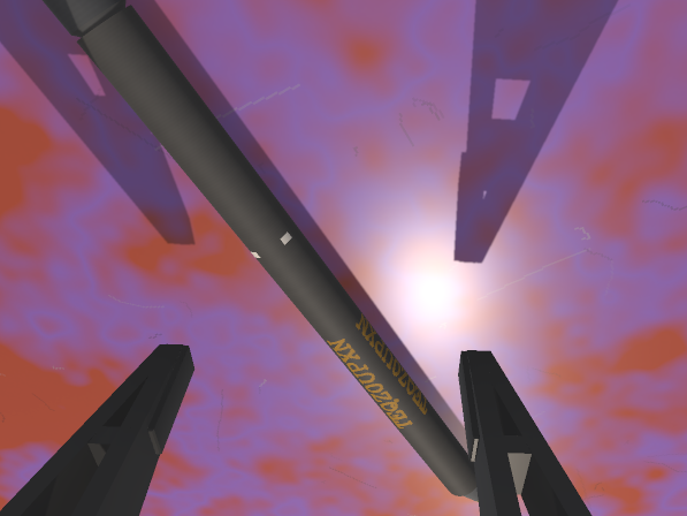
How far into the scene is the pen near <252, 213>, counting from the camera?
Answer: 9.3 cm
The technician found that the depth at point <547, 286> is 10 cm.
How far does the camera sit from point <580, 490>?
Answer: 13.5 cm
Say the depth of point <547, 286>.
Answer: 10 cm
